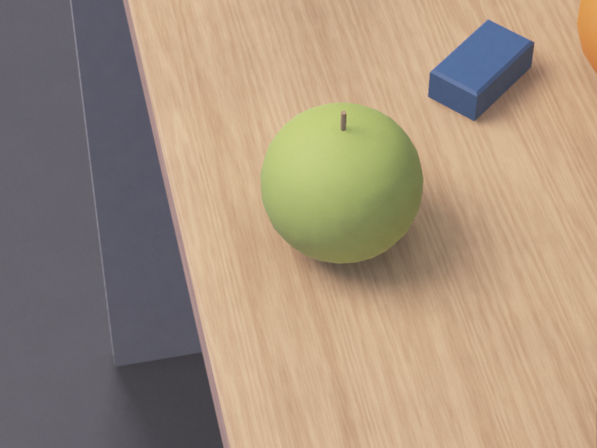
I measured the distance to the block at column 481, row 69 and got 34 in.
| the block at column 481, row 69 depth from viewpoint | 34 in |
